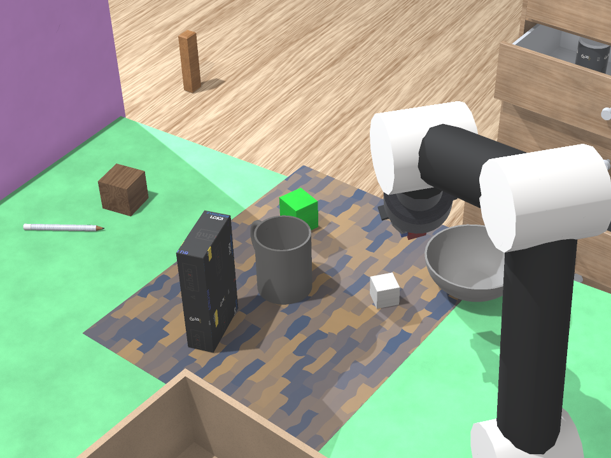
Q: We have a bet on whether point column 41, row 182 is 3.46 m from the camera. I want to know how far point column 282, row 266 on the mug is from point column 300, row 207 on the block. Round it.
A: About 0.16 m
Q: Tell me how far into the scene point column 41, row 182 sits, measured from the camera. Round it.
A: About 1.71 m
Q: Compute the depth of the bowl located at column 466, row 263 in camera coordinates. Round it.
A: About 1.52 m
